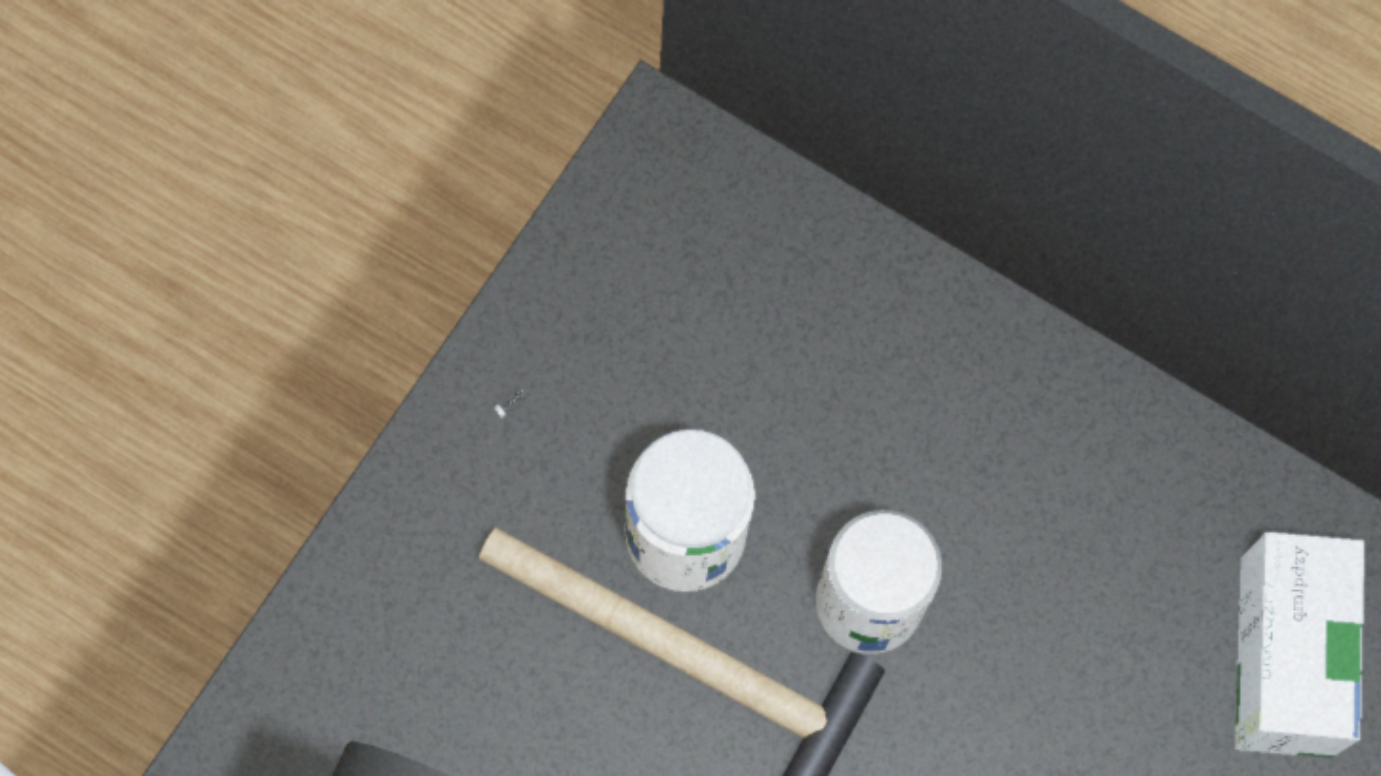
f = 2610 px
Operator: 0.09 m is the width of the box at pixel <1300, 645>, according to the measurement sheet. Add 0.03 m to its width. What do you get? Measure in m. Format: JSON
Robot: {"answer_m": 0.12}
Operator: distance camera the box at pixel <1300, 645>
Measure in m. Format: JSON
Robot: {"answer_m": 1.87}
